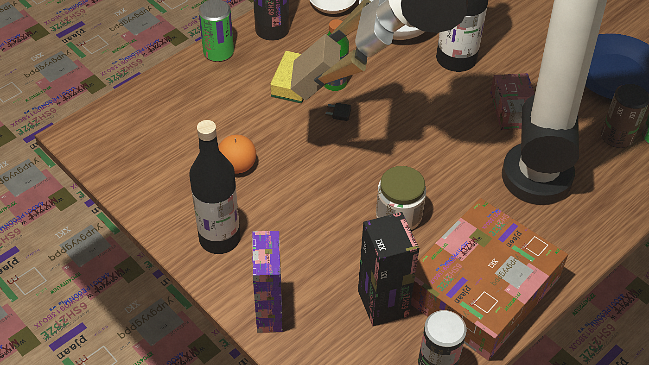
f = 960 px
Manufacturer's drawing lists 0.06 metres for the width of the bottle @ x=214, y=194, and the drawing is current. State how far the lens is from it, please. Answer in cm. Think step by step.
Actual span ≈ 6.0 cm (as stated)
Endpoints: (191, 189), (235, 184)
Span in the image = √((235 - 191)² + (189 - 184)²) = 44 px
Depth = focal length × actual span / span in the image = 960 × 6.0 / 44 = 130.9 cm
